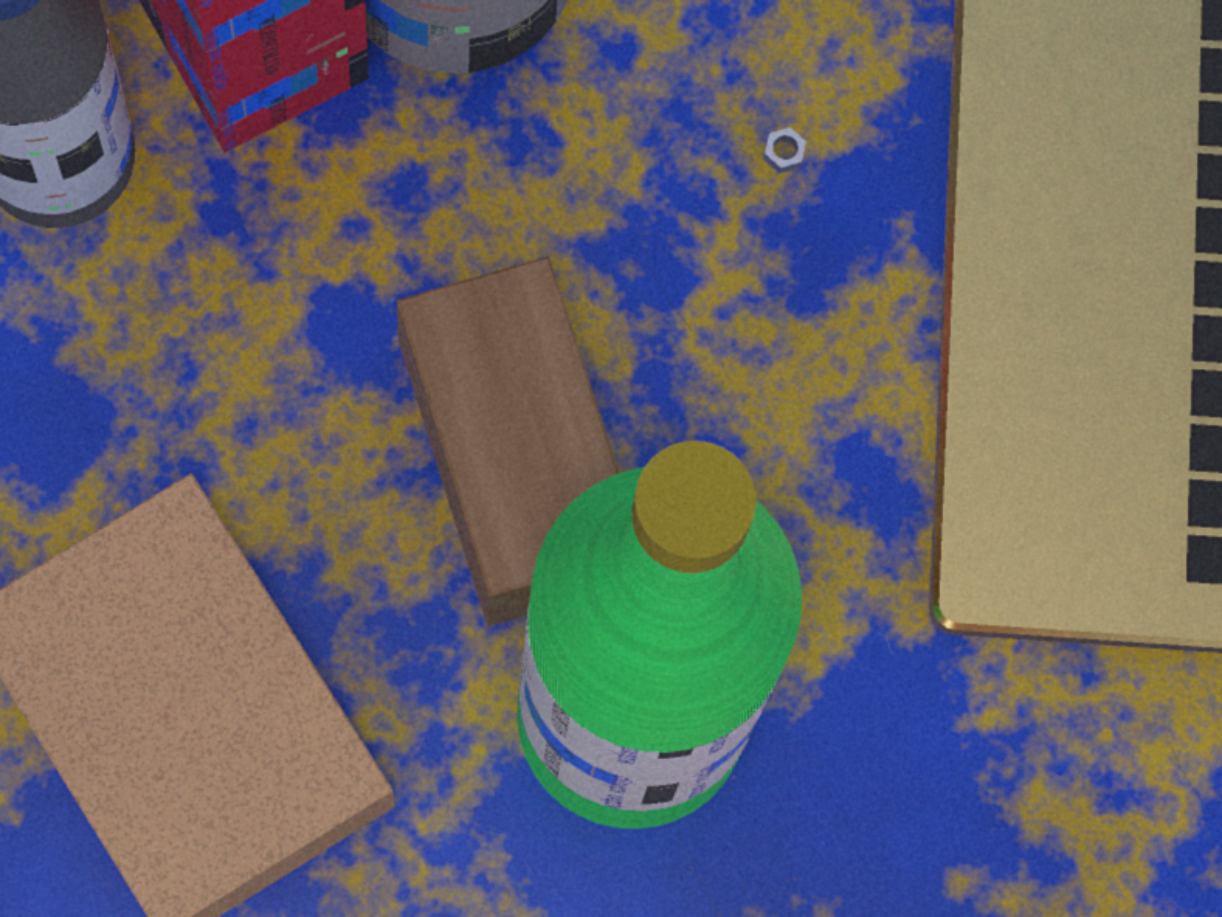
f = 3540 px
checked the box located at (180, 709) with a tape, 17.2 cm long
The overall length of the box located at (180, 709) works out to 17.2 cm.
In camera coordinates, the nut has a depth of 164.2 cm.
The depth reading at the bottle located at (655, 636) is 128.6 cm.
